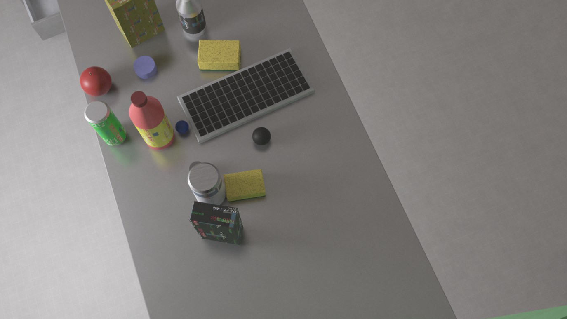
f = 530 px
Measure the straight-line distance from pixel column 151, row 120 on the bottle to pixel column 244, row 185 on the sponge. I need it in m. 0.24
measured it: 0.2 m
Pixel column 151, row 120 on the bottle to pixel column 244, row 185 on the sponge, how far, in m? 0.2
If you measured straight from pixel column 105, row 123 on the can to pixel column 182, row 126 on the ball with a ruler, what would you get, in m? 0.14
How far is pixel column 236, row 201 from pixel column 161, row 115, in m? 0.21
